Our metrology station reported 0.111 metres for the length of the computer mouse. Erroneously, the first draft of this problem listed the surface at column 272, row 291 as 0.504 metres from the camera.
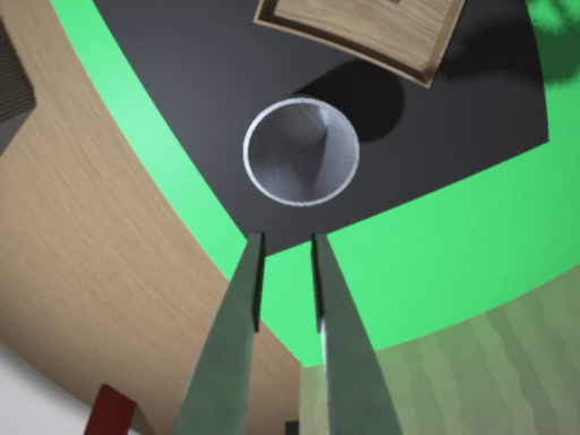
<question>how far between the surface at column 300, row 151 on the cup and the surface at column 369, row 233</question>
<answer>approx. 0.137 metres</answer>
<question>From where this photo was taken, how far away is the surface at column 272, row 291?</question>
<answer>approx. 0.404 metres</answer>
